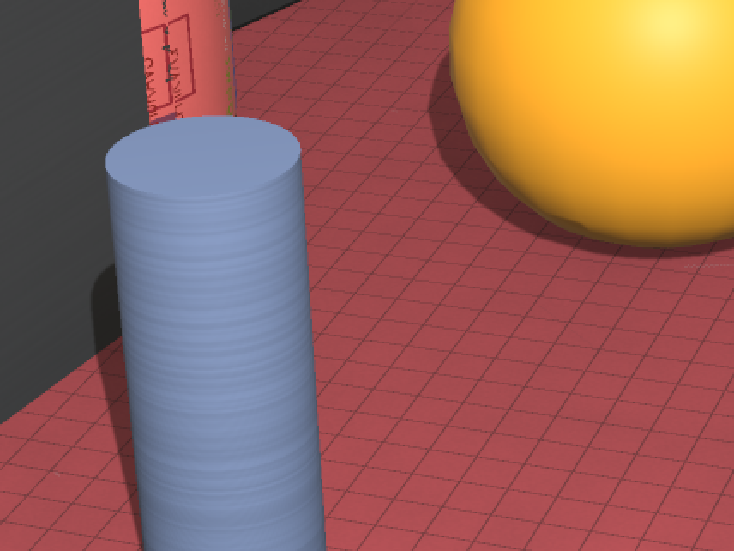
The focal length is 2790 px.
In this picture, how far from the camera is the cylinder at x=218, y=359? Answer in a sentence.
The camera is 405 mm from the cylinder at x=218, y=359.
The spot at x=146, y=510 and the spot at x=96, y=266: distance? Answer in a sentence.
It comes to 82 mm.
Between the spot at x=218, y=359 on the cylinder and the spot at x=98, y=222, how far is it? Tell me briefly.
Estimated: 96 mm.
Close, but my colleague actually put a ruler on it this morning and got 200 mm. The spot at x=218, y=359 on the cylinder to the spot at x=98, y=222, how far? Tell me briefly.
Straight line: 200 mm.
